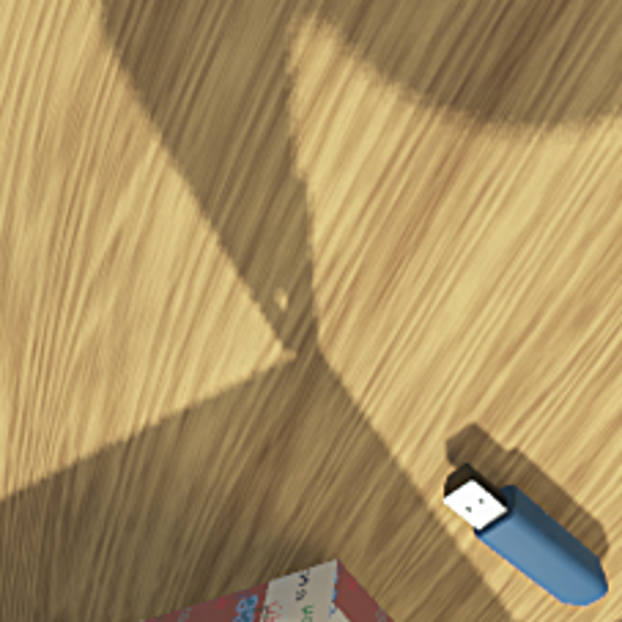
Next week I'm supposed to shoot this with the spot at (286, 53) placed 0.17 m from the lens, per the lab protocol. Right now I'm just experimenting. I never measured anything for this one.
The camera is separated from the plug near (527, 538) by 0.153 m.
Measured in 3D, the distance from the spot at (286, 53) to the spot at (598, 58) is 0.053 m.
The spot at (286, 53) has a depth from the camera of 0.125 m.
